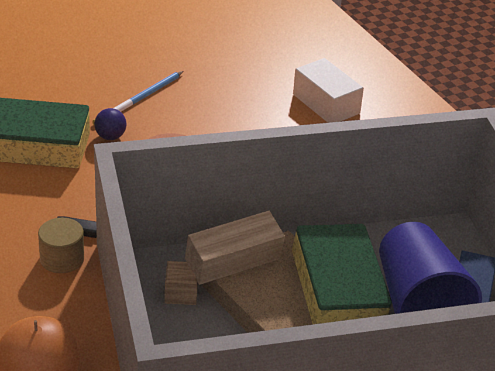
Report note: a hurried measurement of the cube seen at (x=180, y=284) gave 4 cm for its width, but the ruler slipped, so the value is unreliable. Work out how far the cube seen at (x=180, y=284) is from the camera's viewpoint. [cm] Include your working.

Real size: about 2.8 cm
Edge pixels: (165, 282), (197, 283)
Apparent size = sqrt((197 - 165)^2 + (283 - 282)^2) = 32 px
Focal length: about 1230 px
Depth = focal length * real size / apparent size = 1230 * 2.8 / 32 = 107.6 cm
